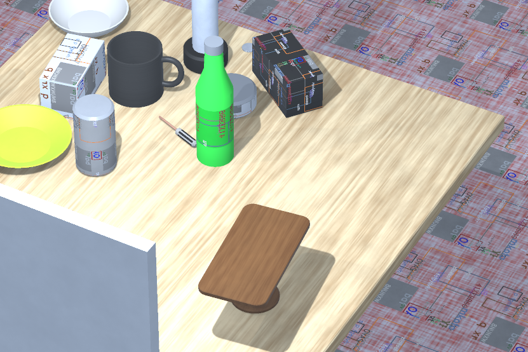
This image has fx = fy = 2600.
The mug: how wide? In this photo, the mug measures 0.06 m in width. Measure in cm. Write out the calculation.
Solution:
True size = 6.0 cm (as stated)
So the width is 6.0 cm.
